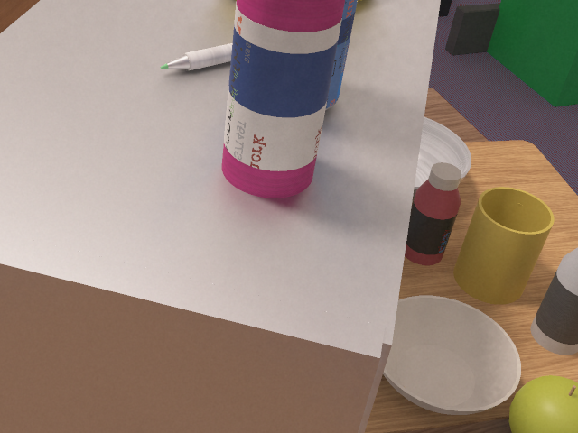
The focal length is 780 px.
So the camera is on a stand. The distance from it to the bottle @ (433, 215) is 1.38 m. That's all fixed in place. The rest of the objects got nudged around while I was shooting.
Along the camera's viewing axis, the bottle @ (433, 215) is 1.38 m out.
